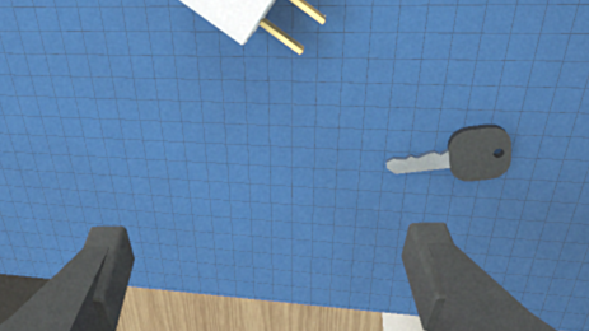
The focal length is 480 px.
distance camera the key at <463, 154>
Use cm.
19.4 centimeters
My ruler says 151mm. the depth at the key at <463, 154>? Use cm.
15.1 centimeters
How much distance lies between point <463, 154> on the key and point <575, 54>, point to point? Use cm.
3.9 centimeters
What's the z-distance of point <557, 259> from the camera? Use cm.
16.8 centimeters
